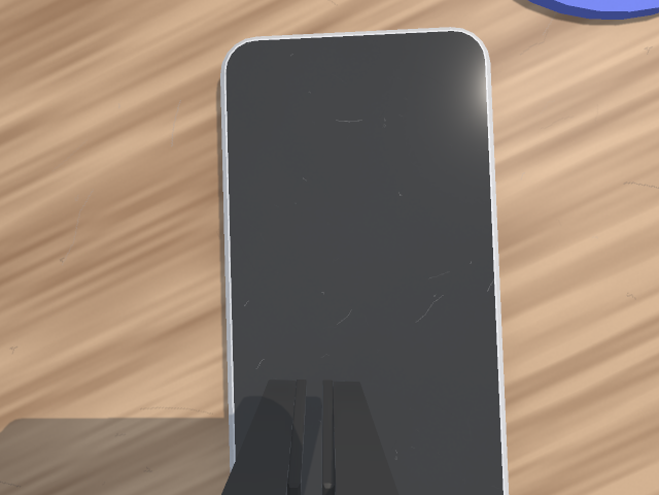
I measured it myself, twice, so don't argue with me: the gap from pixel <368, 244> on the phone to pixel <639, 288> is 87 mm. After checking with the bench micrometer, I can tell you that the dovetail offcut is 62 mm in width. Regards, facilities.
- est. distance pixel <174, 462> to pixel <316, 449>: 48 mm.
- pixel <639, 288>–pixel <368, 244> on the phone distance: 87 mm.
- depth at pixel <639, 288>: 136 mm.
